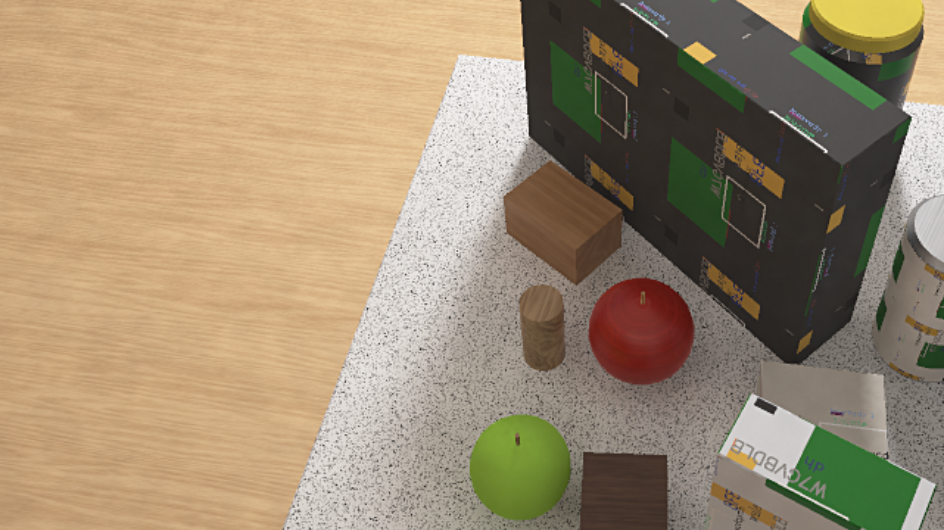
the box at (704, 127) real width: 29.5 cm
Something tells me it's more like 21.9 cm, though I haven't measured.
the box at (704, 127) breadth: 29.5 cm
